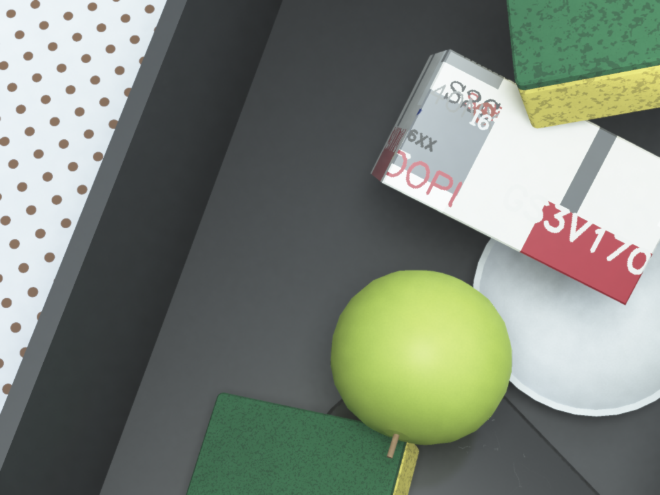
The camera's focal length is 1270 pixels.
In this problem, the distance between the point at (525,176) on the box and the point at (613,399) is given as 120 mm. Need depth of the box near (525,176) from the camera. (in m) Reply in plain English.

0.502 m from the camera.

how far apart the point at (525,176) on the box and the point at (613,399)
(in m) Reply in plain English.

I get 0.12 m.

